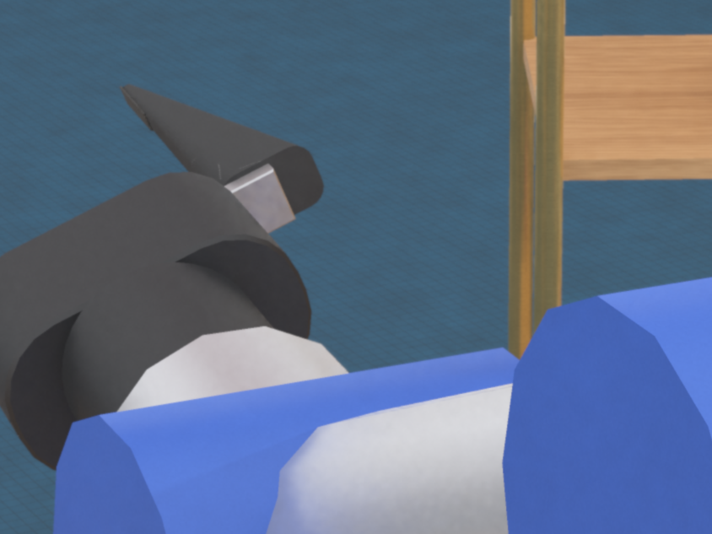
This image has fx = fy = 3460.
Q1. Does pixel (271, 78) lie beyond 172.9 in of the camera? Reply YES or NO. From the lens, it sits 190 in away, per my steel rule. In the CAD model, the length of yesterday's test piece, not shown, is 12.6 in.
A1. YES.

